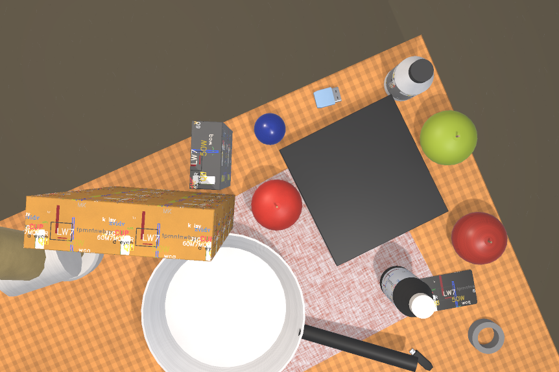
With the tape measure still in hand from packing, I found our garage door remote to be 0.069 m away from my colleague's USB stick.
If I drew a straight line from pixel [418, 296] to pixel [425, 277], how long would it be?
0.158 m.
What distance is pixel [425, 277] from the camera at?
0.851 m.
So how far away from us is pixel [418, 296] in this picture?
0.7 m.
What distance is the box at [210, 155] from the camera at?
0.671 m.
